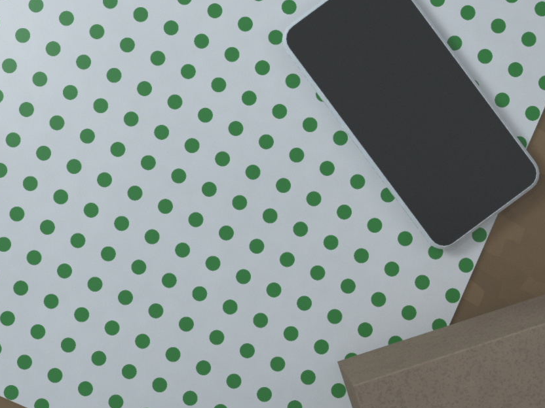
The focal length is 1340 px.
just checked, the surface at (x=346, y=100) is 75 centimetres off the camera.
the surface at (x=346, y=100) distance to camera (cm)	75
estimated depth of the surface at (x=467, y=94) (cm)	75.3
